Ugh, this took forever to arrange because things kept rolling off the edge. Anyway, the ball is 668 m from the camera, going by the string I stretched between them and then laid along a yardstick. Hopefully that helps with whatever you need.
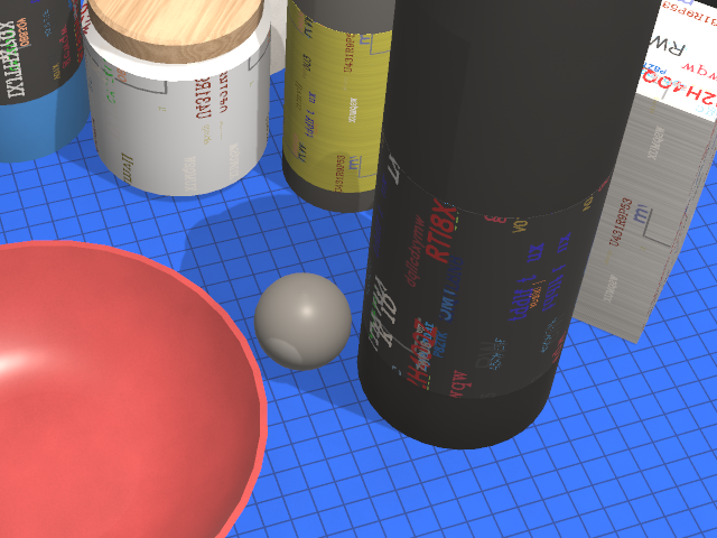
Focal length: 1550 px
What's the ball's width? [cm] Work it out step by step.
668 m can't be right, so I'll go by the picture.
Distance ~ 66.8 cm
Edge pixels: (254, 321), (351, 321)
Size in the image = 351 - 254 = 97 px
Actual size = distance * size in the image / focal length = 66.8 * 97 / 1550 = 4.2 cm
